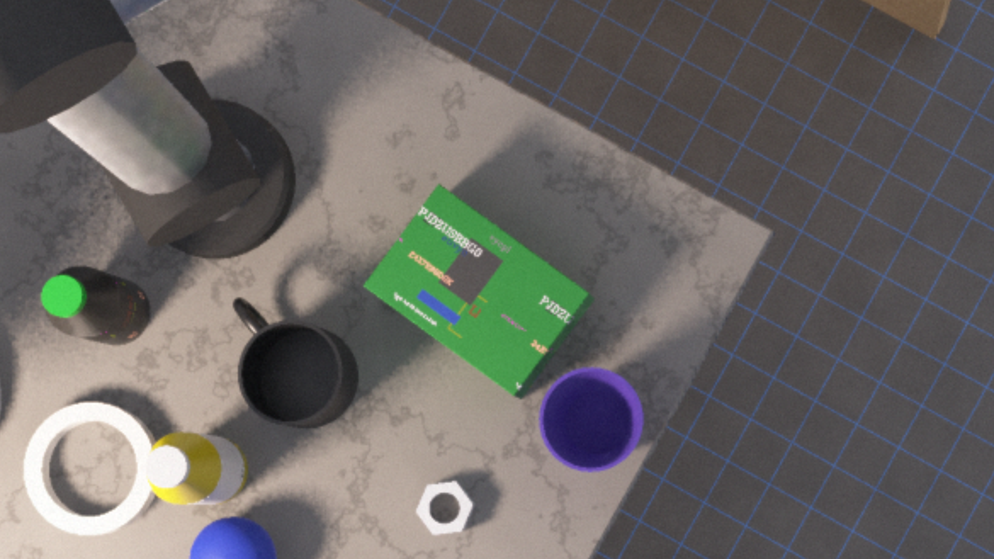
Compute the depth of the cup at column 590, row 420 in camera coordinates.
It's roughly 2.25 m from the lens.
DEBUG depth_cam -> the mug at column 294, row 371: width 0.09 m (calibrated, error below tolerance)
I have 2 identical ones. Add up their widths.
It works out to 0.18 m.
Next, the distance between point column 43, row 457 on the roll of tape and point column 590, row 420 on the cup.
I get 0.41 m.
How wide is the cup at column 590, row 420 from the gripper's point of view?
0.08 m wide.
